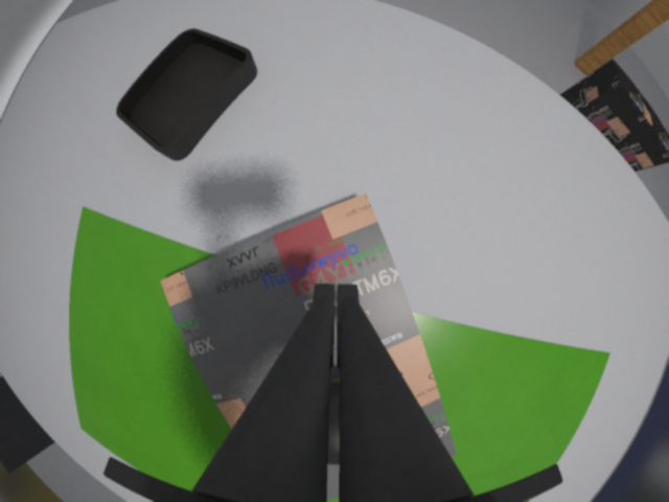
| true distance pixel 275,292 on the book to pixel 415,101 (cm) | 19 |
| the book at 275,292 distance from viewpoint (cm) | 17 |
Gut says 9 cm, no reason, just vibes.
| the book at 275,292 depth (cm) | 17 |
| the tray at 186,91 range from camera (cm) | 19 |
